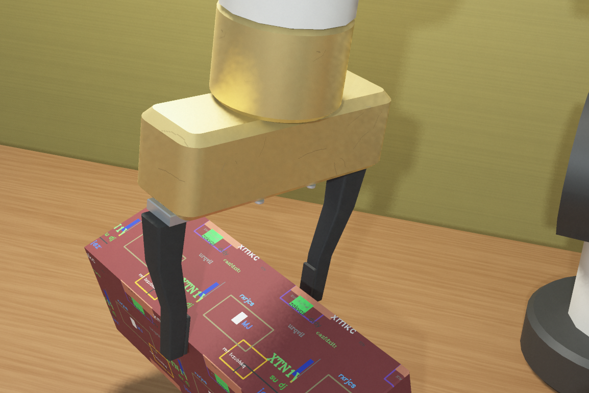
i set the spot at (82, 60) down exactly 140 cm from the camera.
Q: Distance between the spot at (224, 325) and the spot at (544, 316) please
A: Straight line: 34.8 cm.
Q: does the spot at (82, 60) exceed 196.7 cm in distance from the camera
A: no
